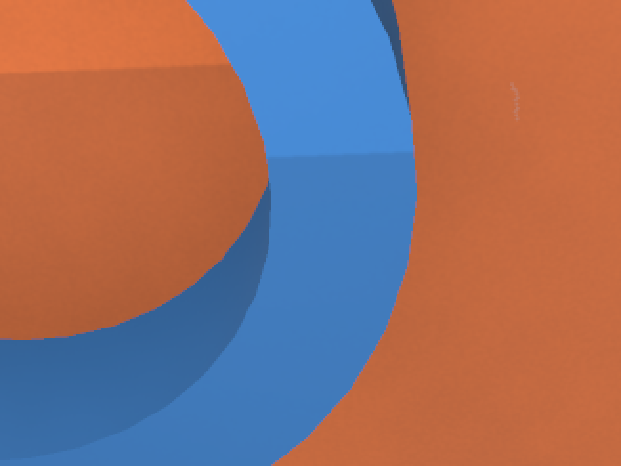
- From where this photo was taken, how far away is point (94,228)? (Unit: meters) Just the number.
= 0.152
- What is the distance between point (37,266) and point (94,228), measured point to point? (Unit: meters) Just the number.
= 0.011
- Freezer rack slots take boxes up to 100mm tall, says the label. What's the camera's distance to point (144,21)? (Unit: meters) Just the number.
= 0.136
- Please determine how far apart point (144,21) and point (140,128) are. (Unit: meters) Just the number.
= 0.015
